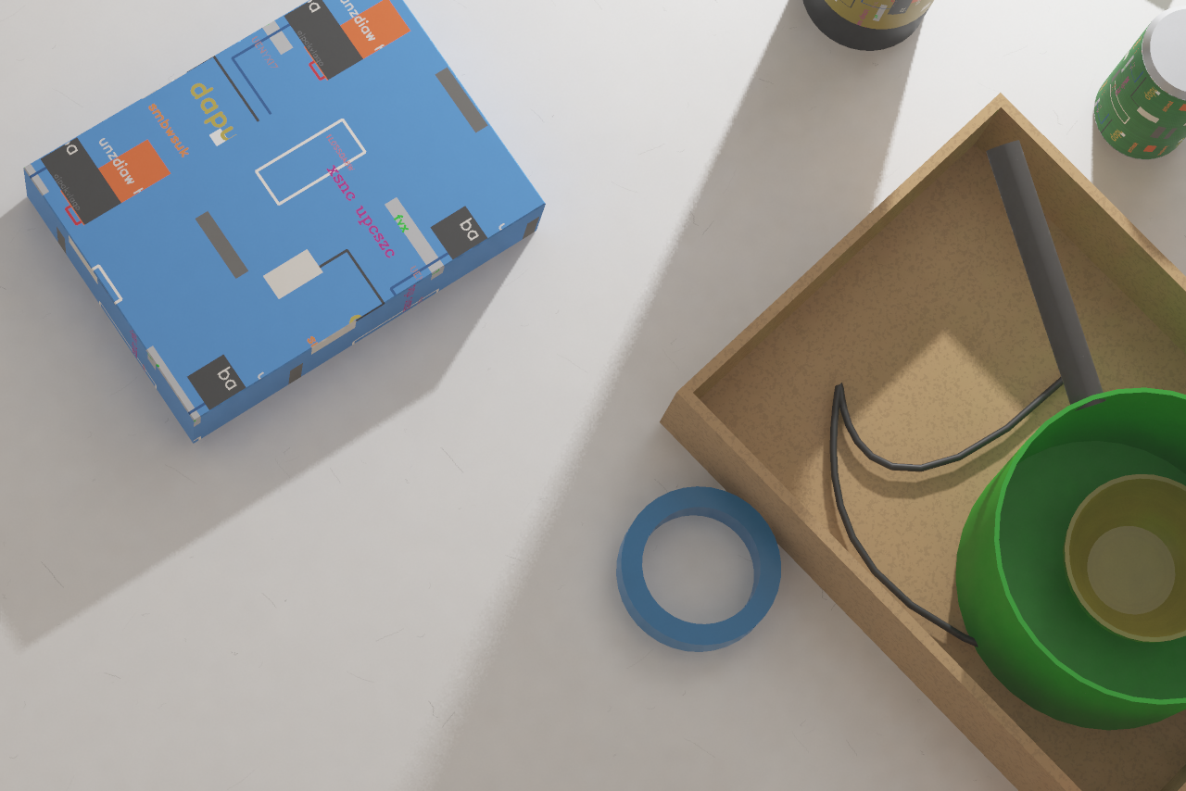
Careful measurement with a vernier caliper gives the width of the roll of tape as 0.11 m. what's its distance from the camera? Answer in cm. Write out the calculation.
Real size ~ 11.0 cm, as given
Edges: (638, 514), (757, 623)
Apparent size = sqrt((757 - 638)**2 + (623 - 514)**2) = 161 px
Focal length ~ 3260 px
Depth = focal length * real size / apparent size = 3260 * 11.0 / 161 = 222.7 cm
